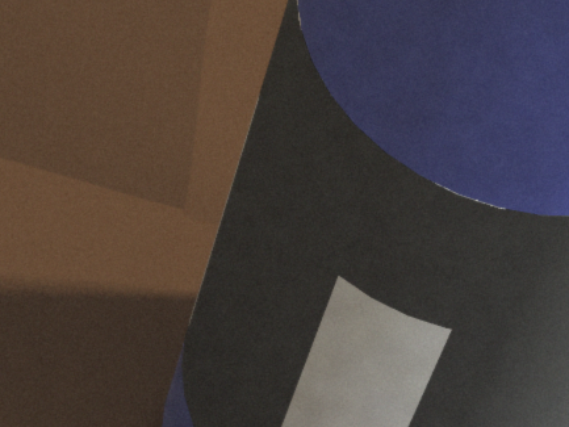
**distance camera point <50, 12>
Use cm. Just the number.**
37.8

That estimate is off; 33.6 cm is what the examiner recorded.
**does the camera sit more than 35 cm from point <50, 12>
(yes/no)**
No

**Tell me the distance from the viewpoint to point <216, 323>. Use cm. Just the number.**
27.8

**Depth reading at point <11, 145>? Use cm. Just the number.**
32.4

